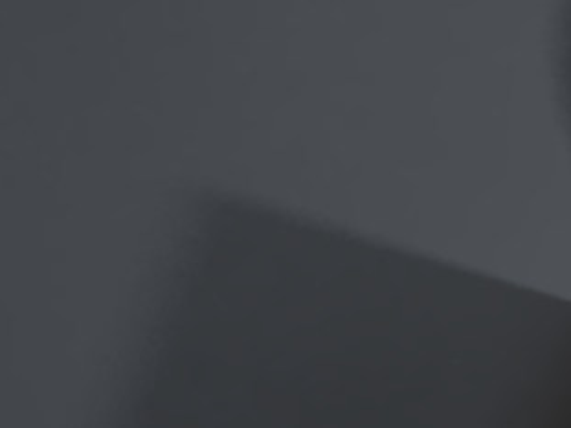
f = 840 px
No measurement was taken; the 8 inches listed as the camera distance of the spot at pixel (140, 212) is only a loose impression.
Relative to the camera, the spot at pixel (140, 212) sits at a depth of 8.2 inches.
